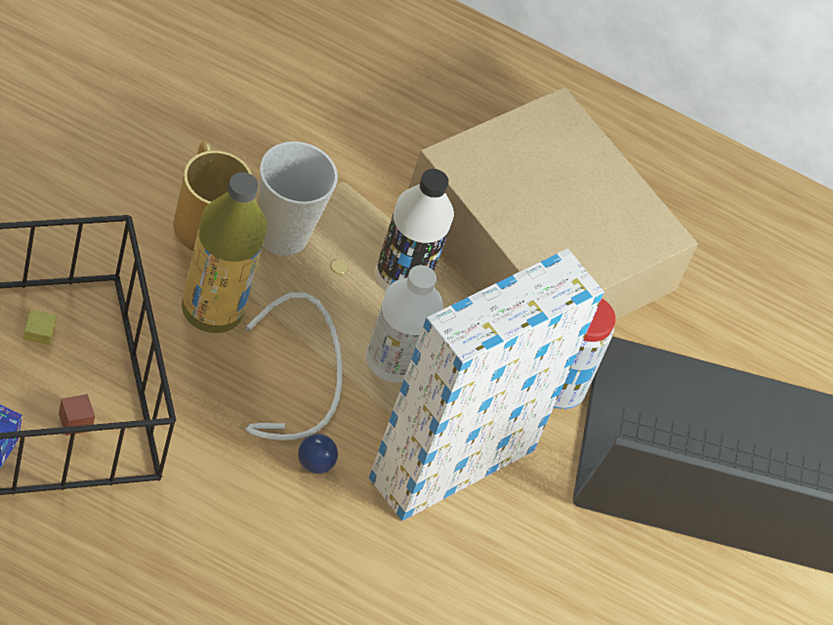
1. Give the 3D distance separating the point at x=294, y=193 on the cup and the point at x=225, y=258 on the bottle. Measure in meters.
~0.2 metres.
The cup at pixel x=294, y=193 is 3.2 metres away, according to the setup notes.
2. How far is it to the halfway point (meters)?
1.6 metres.
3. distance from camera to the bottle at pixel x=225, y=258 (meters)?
~3 metres.
